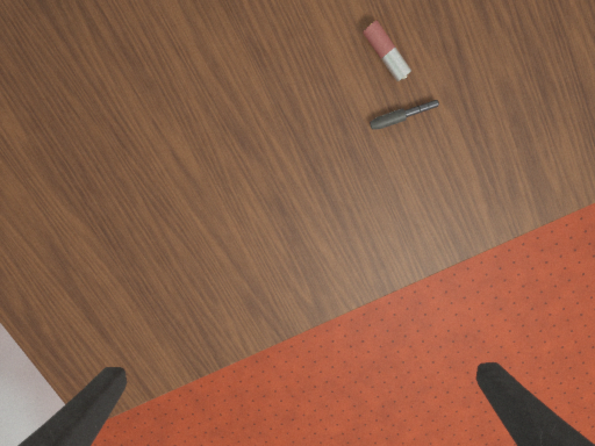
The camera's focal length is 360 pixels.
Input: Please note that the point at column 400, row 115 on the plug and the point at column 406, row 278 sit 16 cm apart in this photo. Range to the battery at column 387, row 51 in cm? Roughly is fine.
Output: 30
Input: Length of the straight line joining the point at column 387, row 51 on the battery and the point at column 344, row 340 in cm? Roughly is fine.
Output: 93
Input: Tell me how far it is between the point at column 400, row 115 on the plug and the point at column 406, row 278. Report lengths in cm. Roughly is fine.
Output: 16
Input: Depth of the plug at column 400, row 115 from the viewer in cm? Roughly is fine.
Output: 31
